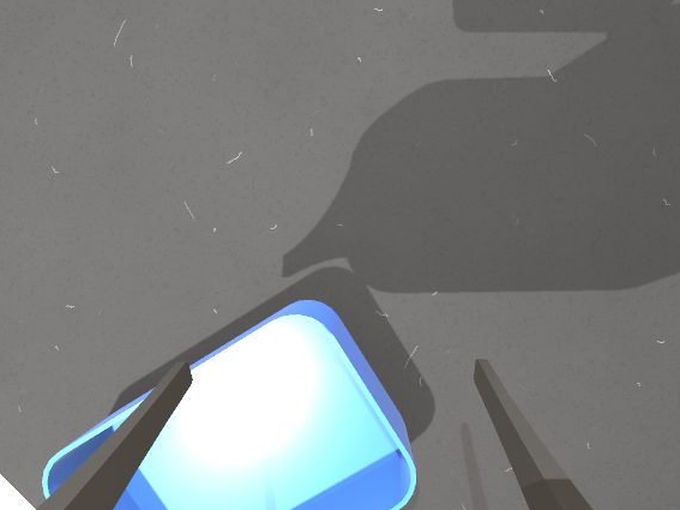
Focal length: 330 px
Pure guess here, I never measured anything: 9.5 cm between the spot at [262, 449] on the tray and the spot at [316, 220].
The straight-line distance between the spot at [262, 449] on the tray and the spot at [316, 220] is 11.1 cm.
